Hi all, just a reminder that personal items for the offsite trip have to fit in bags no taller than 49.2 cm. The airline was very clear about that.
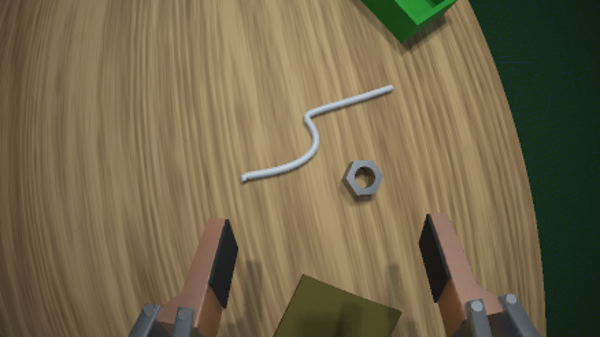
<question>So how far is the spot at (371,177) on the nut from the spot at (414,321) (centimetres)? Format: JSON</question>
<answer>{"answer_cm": 13}</answer>
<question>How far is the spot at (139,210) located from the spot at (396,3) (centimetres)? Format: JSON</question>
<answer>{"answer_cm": 26.7}</answer>
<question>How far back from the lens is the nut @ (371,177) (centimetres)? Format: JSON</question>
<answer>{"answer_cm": 23.6}</answer>
